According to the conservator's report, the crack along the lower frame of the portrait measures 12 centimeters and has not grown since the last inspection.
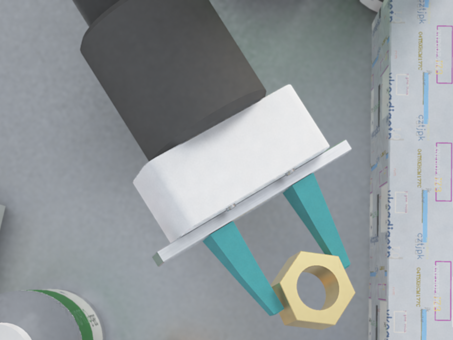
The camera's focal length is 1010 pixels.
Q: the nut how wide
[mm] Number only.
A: 34
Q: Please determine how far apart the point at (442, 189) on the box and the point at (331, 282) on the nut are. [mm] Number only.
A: 91
